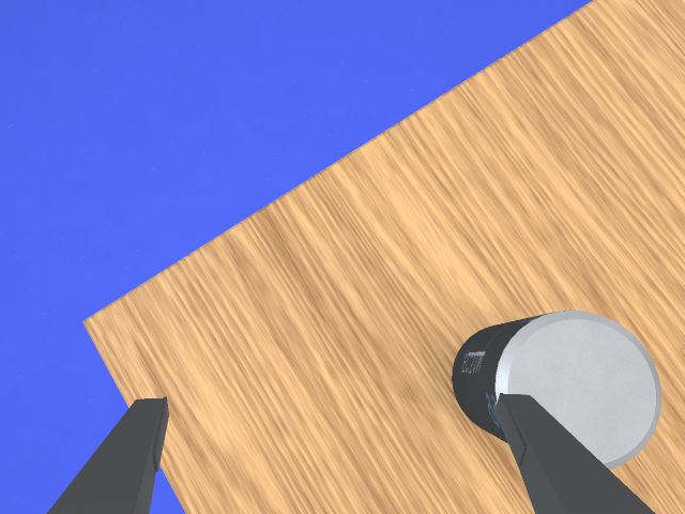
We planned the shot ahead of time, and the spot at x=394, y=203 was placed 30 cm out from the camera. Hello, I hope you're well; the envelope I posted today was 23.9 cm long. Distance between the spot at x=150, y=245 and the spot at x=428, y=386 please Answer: About 69 cm
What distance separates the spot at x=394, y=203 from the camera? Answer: 30 cm
